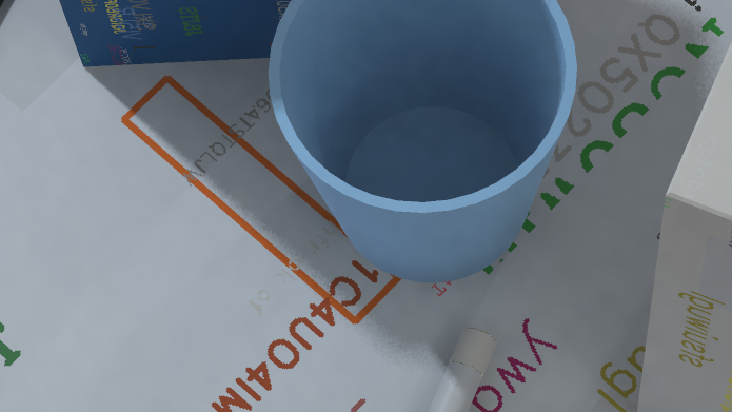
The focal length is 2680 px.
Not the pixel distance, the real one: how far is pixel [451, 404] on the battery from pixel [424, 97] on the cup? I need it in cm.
9.6 centimetres
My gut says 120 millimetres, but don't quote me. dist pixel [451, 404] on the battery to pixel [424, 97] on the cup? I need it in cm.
9.6 centimetres
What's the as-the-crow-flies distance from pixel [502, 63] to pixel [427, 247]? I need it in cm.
6.3 centimetres
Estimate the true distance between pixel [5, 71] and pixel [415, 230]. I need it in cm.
16.4 centimetres
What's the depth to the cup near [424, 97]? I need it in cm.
79.8 centimetres
